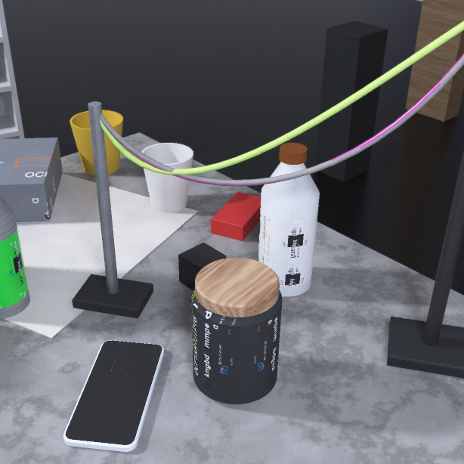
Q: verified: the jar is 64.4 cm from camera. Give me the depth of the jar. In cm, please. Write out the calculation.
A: Depth: about 64.4 cm (as stated)
No estimate is needed, so the answer is 64.4 cm.
